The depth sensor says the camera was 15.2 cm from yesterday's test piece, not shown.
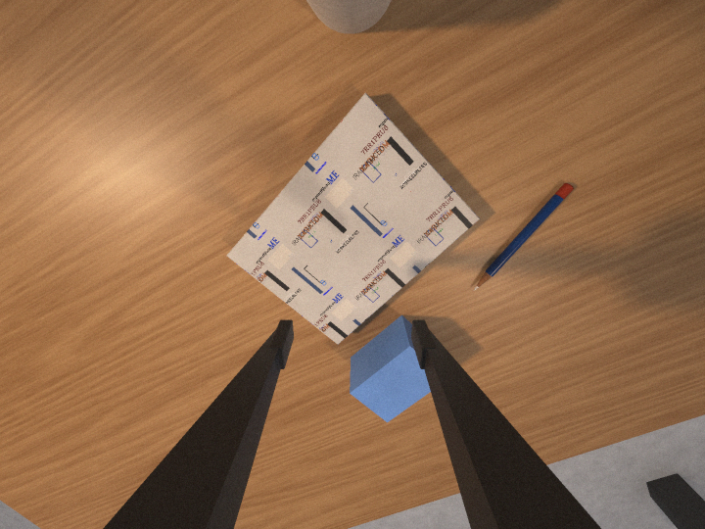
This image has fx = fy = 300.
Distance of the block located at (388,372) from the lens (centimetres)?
25.6 cm.
